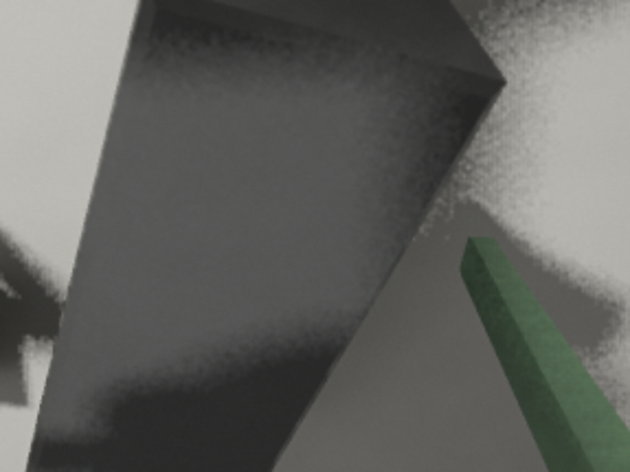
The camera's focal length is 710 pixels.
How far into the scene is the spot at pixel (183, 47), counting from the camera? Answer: 6.4 centimeters
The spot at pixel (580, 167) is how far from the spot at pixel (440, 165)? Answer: 5.8 centimeters
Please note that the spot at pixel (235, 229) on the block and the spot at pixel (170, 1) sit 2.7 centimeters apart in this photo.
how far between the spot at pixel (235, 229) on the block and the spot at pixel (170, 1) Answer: 2.7 centimeters
